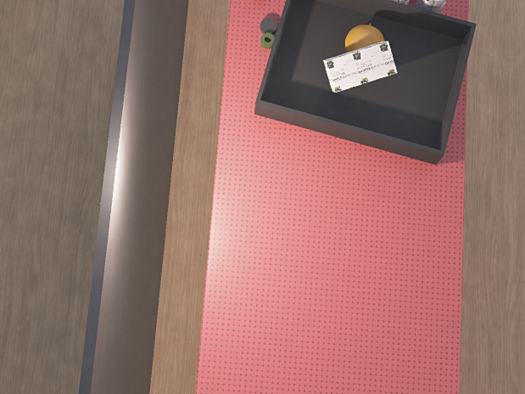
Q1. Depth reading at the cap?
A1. Measured from the camera, the cap is 191cm away.

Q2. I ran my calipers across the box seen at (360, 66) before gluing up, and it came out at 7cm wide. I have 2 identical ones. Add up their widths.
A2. It works out to 14cm.

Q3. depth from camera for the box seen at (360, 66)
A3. The distance from the camera to the box seen at (360, 66) is 182cm.

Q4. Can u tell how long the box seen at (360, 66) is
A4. The span of the box seen at (360, 66) along its longest direction is 14cm.

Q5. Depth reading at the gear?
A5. The camera is separated from the gear by 196cm.

